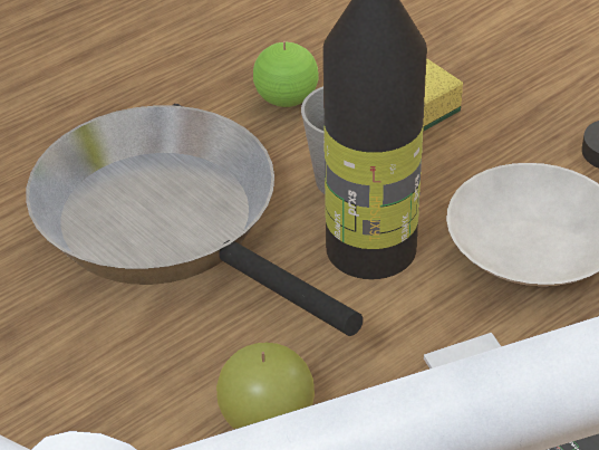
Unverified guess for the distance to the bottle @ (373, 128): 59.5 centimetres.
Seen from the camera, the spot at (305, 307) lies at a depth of 113.9 centimetres.
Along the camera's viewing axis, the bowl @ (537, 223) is 128.5 centimetres out.
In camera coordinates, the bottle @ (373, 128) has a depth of 111.7 centimetres.
